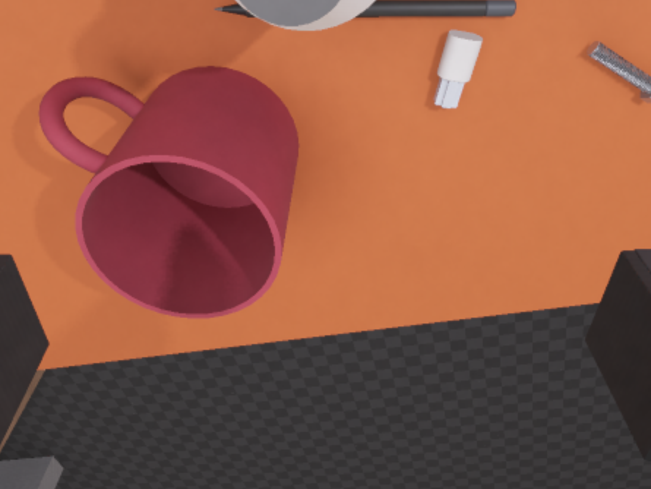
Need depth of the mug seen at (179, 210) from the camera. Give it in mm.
338
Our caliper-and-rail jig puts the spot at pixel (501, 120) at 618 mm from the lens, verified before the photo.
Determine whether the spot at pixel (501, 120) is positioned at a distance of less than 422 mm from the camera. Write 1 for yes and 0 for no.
0
